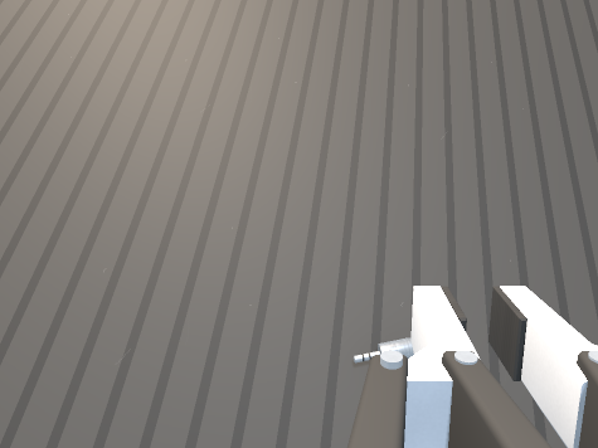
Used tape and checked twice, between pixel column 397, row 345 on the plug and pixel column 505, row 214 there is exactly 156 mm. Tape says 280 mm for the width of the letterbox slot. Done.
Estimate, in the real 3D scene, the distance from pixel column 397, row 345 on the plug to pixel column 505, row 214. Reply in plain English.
Based on your figure, 156 mm.
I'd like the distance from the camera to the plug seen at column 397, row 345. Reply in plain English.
The camera is 323 mm from the plug seen at column 397, row 345.
